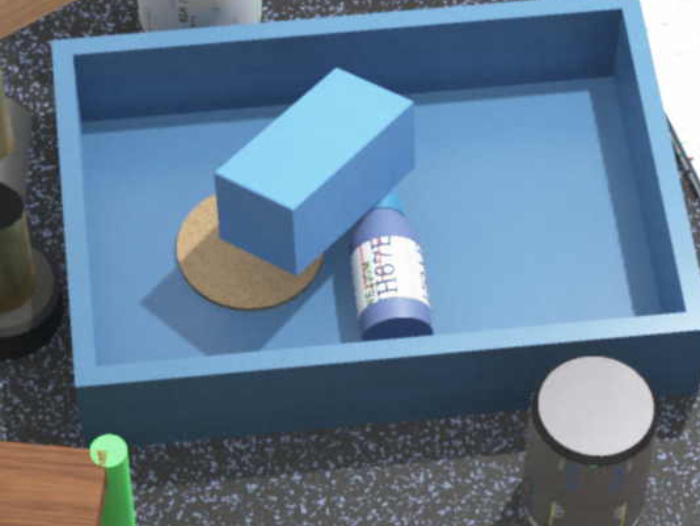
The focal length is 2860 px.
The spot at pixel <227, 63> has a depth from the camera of 1.84 meters.
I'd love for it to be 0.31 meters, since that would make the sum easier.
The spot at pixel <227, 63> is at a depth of 1.84 meters.
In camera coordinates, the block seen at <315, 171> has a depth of 1.74 meters.
